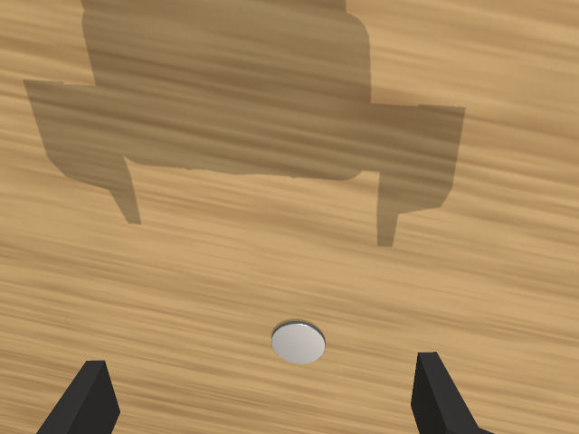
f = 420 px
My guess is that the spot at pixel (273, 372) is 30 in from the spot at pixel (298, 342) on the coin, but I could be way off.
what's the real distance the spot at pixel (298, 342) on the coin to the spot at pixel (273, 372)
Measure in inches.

1

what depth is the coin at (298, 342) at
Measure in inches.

7

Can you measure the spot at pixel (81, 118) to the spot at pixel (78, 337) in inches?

4

